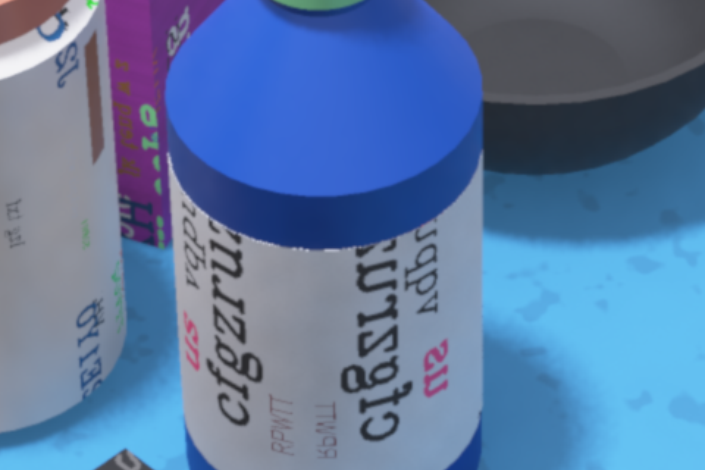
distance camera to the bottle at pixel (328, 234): 1.045 m
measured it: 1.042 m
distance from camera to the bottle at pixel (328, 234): 1.042 m
